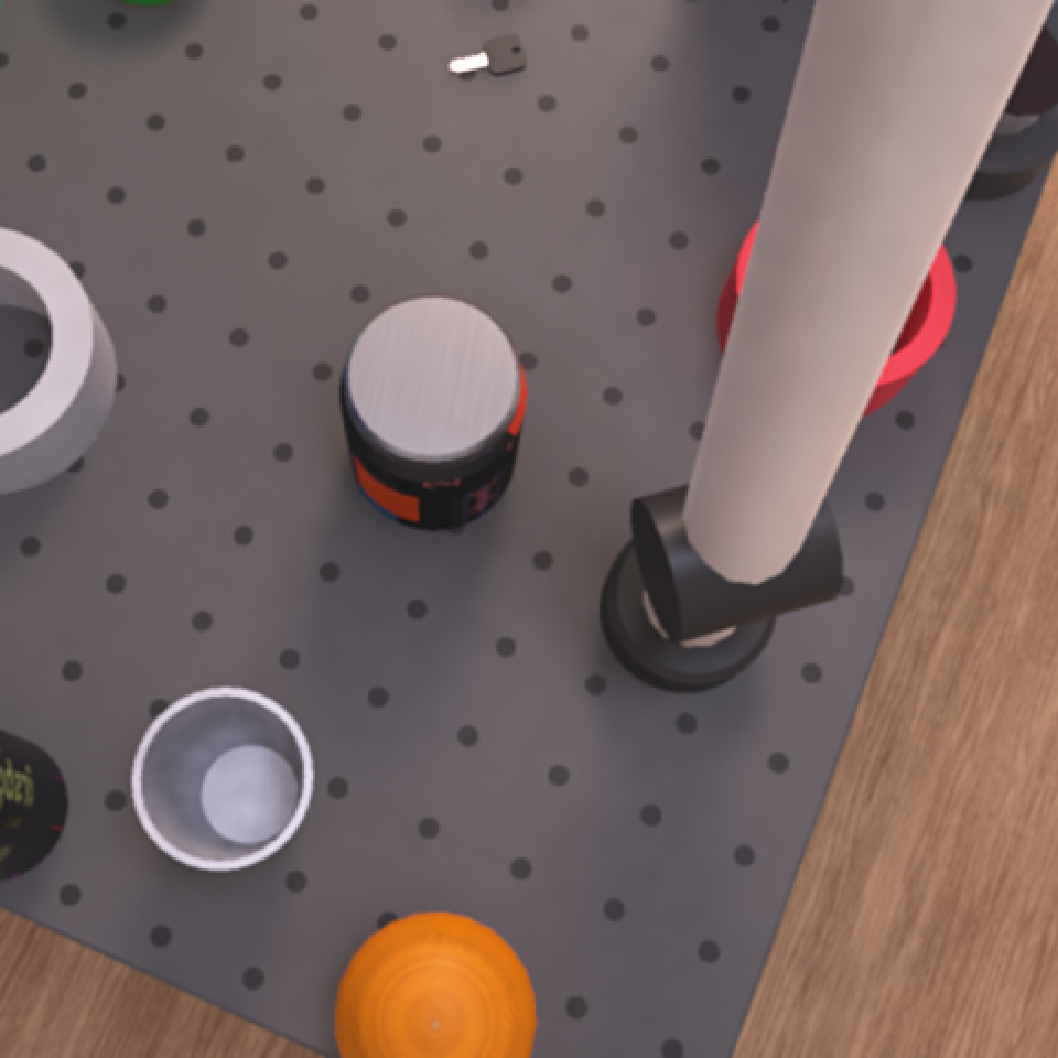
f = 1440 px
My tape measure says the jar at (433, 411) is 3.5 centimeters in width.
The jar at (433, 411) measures 3.5 centimeters across.
